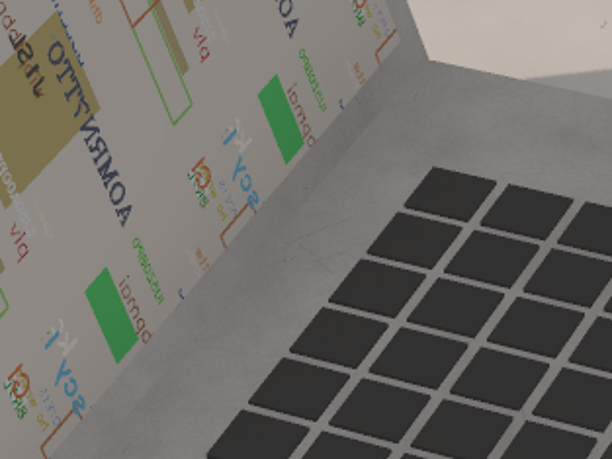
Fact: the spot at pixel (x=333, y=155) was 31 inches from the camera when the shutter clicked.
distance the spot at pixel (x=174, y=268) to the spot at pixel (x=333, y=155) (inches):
3
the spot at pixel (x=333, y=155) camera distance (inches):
31
